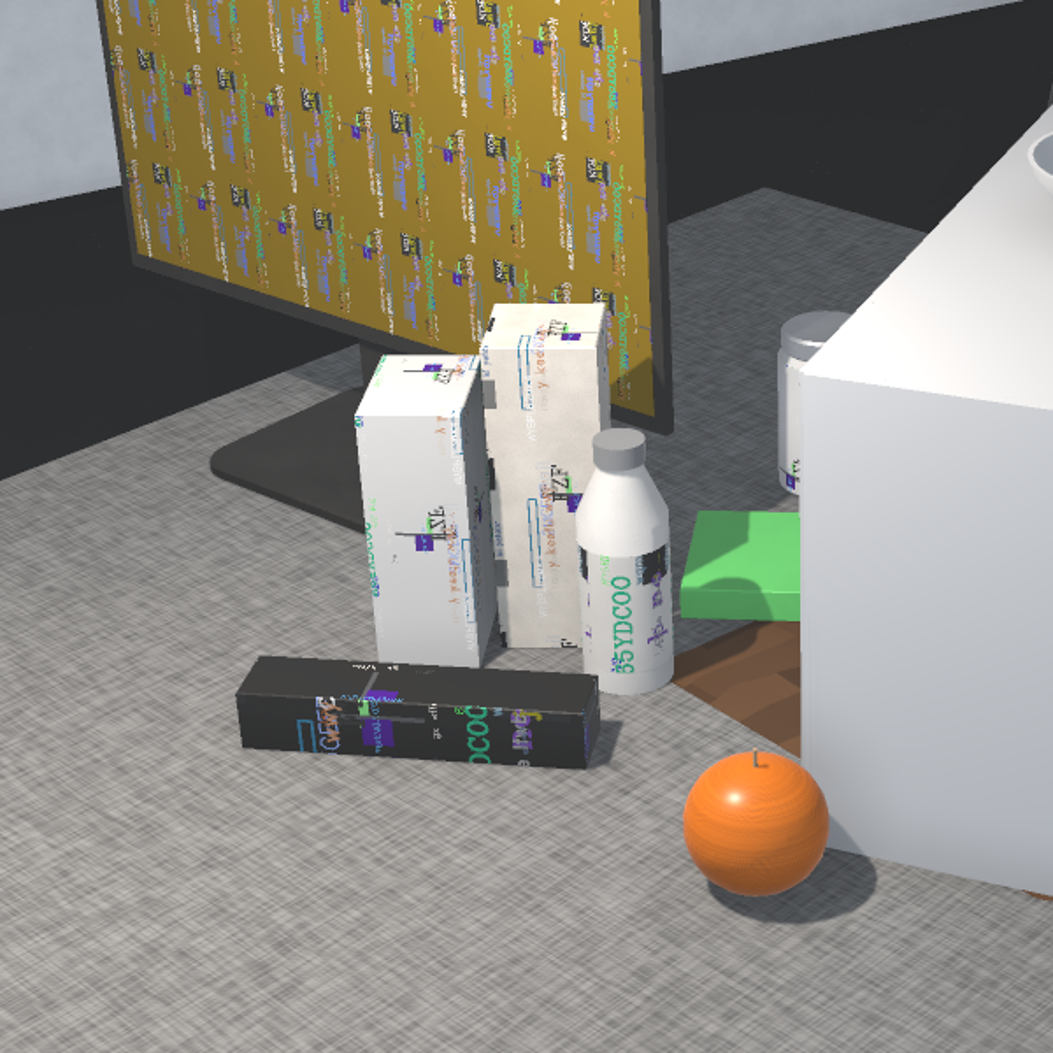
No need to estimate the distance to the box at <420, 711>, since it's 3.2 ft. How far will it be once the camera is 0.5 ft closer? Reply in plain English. That would be 2.7 ft.
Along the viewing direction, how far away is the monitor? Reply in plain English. 3.8 ft from the camera.
